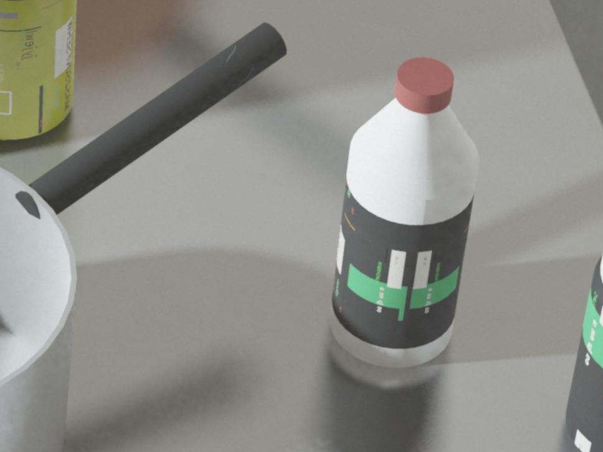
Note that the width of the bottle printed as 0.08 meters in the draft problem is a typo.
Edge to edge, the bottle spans 0.07 meters.
